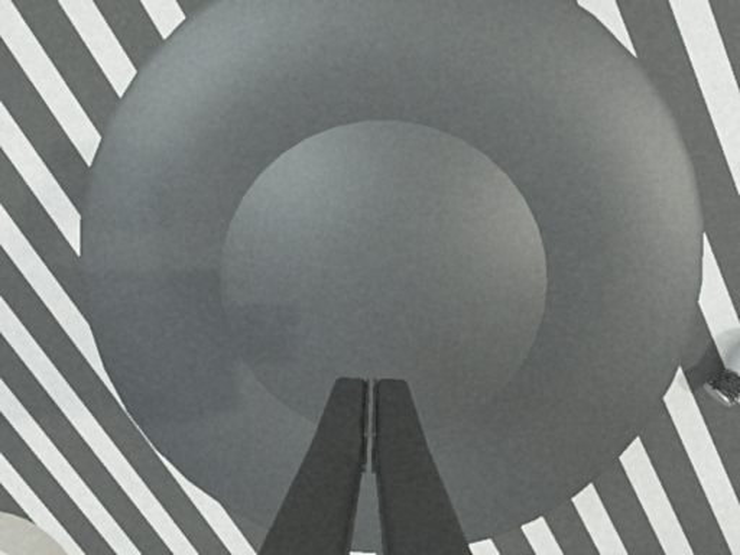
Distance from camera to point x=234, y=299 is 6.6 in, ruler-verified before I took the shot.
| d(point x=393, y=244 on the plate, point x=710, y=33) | 5.9 in. |
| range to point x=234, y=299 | 6.6 in. |
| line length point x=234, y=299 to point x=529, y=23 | 6.4 in. |
